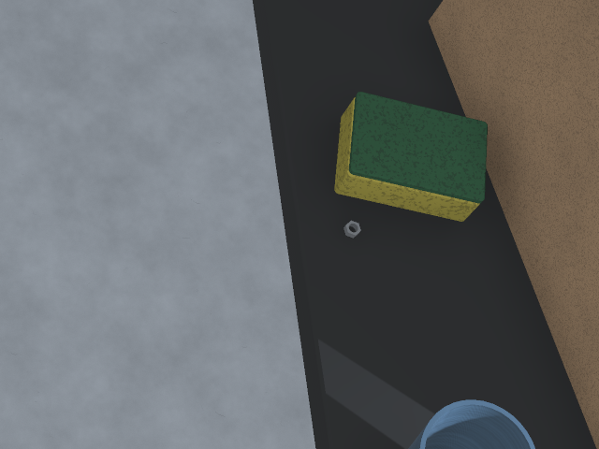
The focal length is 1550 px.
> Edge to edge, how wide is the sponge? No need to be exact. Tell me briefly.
The width of the sponge is 7 cm.
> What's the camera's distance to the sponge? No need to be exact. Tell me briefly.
Along the camera's viewing axis, the sponge is 104 cm out.
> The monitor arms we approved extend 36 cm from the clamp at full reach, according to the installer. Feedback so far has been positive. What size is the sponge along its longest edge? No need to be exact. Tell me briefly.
The longest visible dimension of the sponge is 10 cm.
